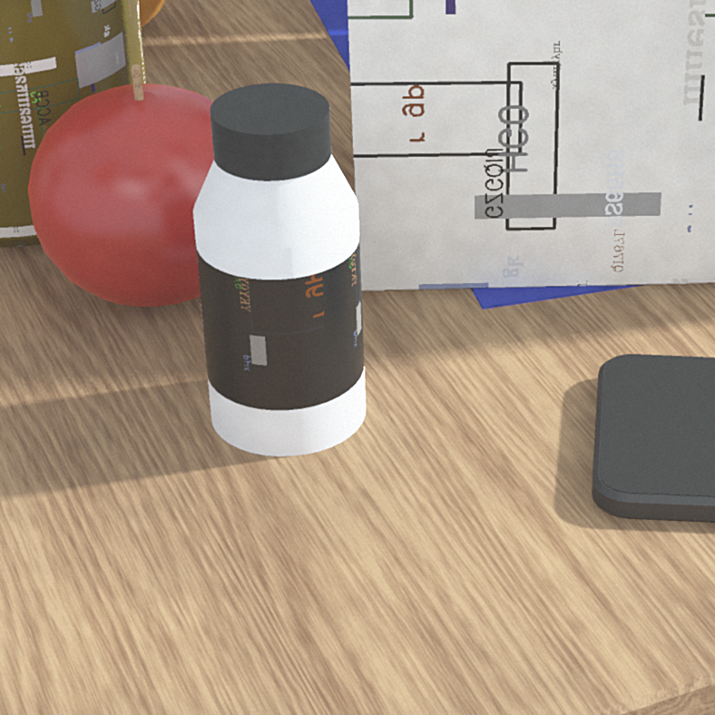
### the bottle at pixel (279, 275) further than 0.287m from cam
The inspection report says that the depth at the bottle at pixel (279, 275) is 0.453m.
Yes

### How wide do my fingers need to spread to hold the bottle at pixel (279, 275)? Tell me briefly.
0.037m wide.

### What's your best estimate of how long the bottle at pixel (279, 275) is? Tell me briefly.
0.088m end to end.

